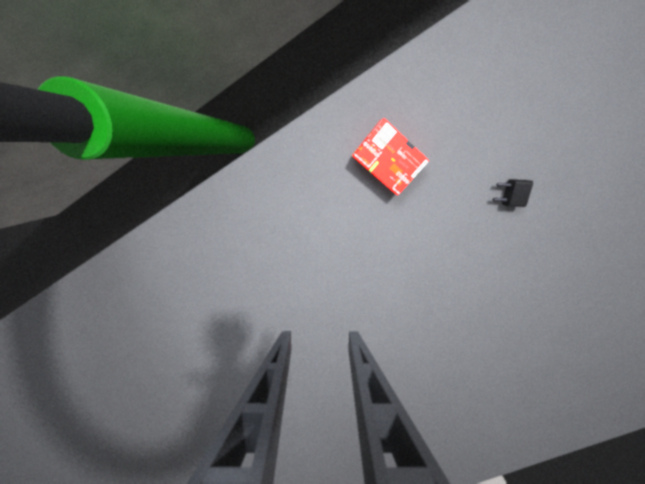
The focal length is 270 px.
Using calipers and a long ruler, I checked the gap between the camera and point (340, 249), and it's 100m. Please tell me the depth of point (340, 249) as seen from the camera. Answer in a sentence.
I think there's been a mix-up: it looks like 0.382m, not 100m.
